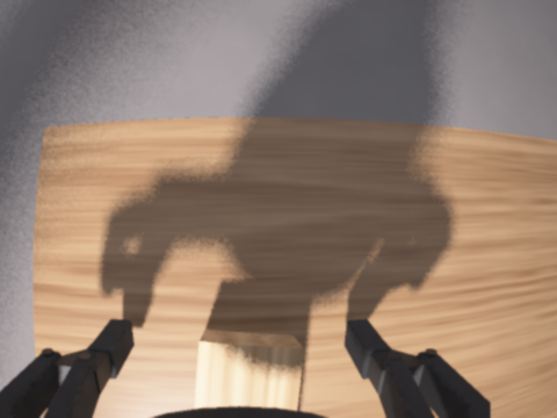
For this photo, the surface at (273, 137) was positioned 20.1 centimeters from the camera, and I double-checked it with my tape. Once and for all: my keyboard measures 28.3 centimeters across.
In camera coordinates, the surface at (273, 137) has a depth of 20.1 centimeters.
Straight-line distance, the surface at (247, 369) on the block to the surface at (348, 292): 7.2 centimeters.
